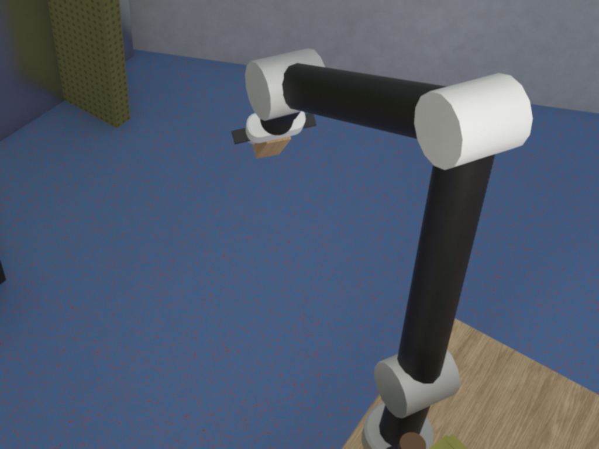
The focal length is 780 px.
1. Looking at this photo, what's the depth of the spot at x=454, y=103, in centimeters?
69.1 cm
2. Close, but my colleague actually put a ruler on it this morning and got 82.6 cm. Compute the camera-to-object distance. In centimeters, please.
82.6 cm
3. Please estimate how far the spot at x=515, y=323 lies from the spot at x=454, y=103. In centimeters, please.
227.1 cm
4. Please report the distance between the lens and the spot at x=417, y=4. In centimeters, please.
363.6 cm
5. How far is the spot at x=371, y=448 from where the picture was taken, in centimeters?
127.1 cm
